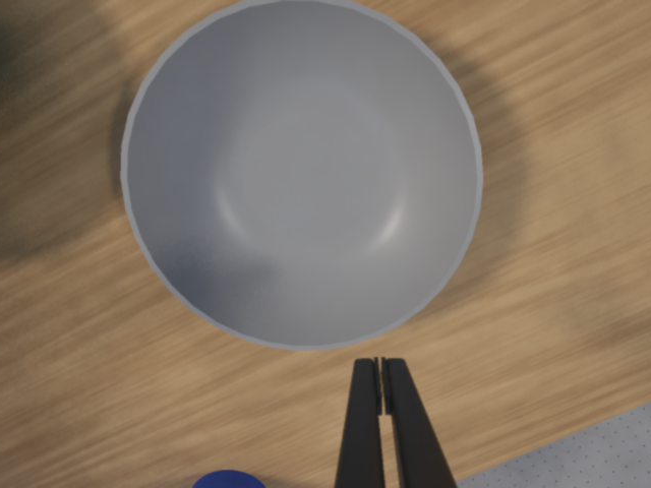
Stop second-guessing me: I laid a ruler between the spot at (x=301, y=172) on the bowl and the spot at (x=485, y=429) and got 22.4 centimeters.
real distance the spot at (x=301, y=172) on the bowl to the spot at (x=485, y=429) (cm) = 22.4
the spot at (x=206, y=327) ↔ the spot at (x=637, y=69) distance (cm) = 29.6
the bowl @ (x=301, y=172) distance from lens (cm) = 25.9
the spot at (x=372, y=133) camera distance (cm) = 25.1
